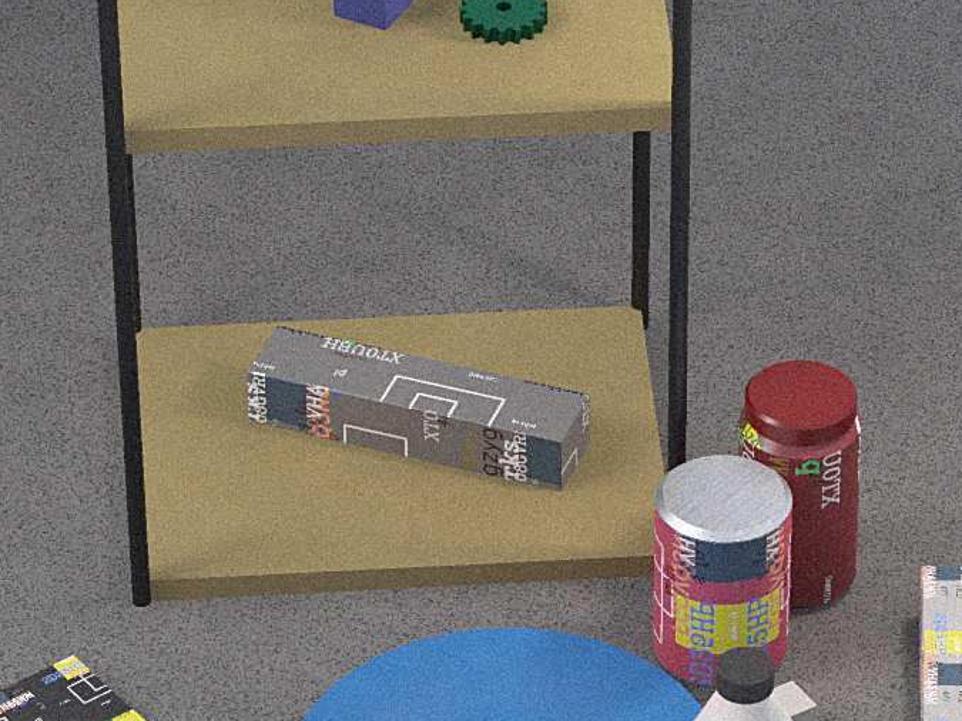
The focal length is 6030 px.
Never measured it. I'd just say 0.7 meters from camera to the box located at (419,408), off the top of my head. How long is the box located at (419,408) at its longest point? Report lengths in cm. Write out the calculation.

Depth ~ 341.1 cm
Endpoints: (249, 370), (587, 445)
Size in pixels = sqrt((587 - 249)**2 + (445 - 370)**2) = 346 px
True size = depth * size in pixels / focal length = 341.1 * 346 / 6030 = 19.6 cm
